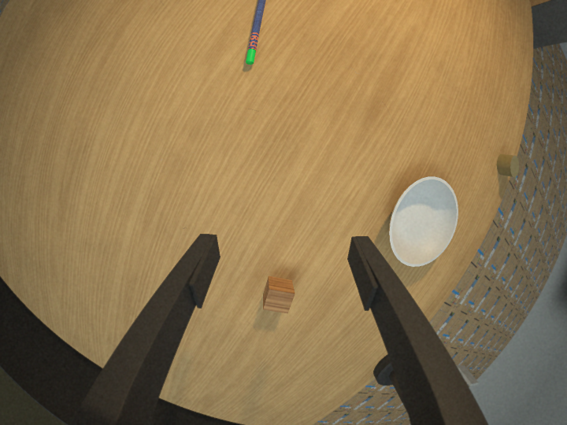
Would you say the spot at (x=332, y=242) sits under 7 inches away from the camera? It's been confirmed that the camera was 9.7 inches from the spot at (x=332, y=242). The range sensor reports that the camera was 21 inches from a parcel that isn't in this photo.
no
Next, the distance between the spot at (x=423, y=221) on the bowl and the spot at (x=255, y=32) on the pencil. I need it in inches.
roughly 11.3 inches
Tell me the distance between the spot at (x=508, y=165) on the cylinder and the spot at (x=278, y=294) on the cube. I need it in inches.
roughly 14.9 inches
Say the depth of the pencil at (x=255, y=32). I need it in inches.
roughly 7 inches
